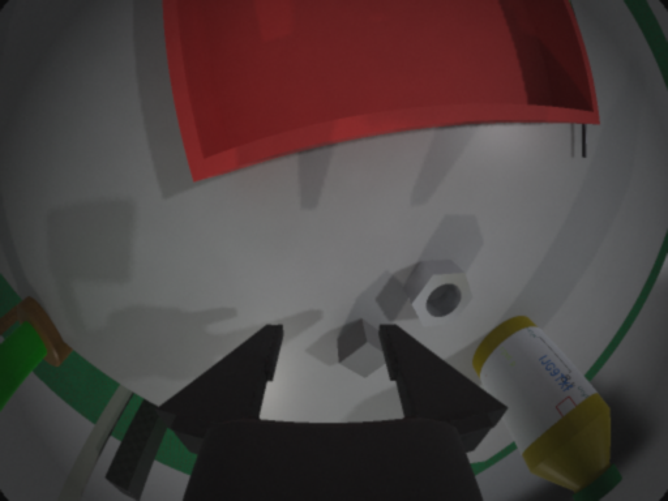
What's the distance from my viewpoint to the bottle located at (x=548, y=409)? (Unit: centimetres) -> 8.6 cm.
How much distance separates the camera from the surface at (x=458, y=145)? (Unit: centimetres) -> 11.1 cm.
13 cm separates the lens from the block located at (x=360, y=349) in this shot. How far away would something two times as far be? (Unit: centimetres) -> 26 cm.
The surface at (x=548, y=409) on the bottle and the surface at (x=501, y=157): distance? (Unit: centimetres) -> 14.7 cm.
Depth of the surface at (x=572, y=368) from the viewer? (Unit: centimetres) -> 9.9 cm.
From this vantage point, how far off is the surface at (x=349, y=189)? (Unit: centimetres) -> 12.1 cm.
